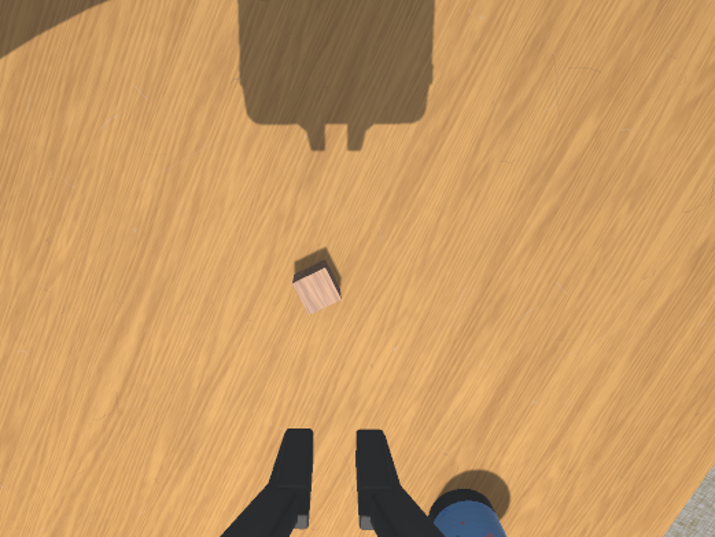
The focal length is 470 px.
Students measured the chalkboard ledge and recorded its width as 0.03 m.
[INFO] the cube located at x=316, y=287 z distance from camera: 0.35 m
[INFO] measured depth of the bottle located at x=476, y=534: 0.38 m
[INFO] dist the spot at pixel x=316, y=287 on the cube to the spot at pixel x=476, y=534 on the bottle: 0.23 m
